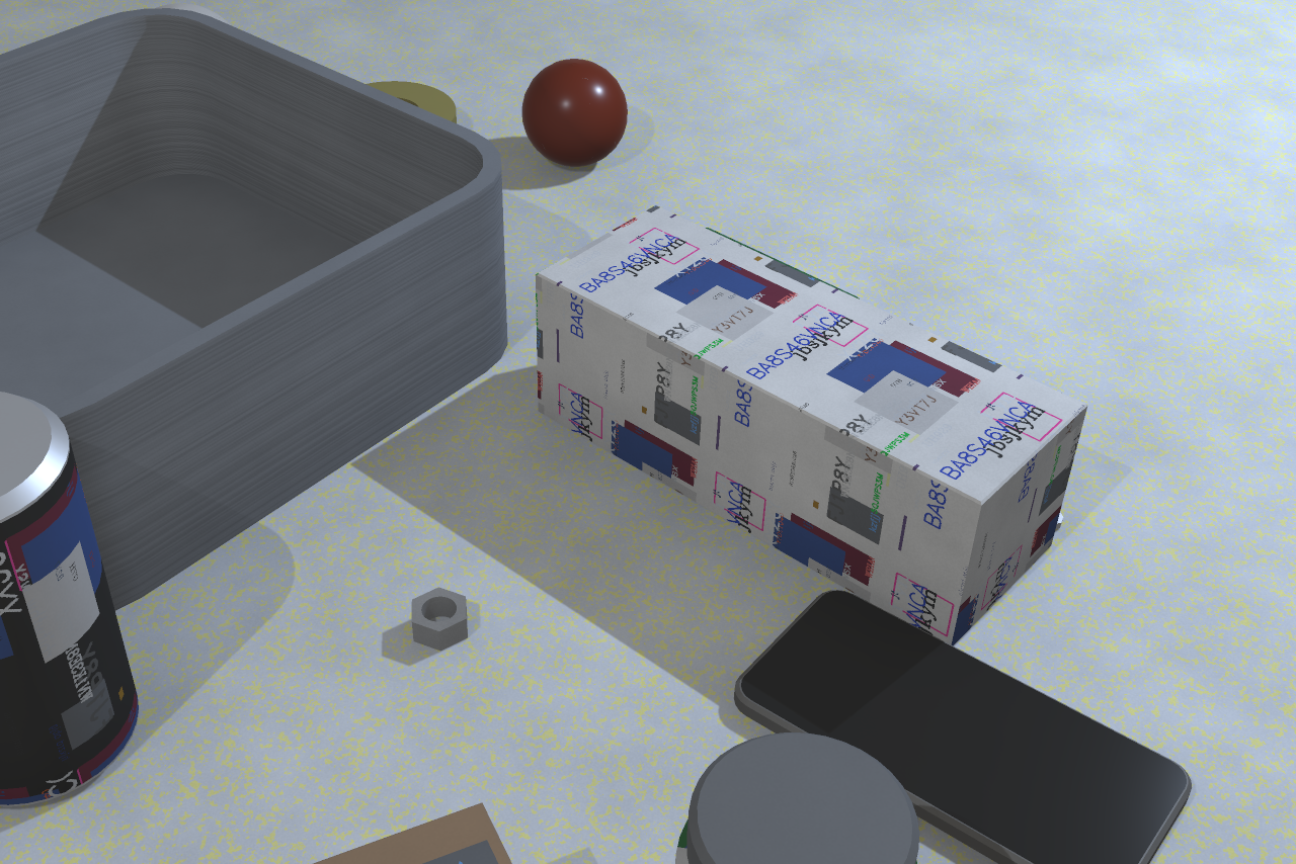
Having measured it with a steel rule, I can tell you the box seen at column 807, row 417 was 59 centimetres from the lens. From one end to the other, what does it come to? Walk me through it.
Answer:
Depth ≈ 59.0 cm (given)
Edges: (536, 300), (1052, 540)
Size in the image = √((1052 - 536)² + (540 - 300)²) = 569 px
Focal length ≈ 1550 px
Physical size = depth × size in the image / focal length = 59.0 × 569 / 1550 = 21.7 cm
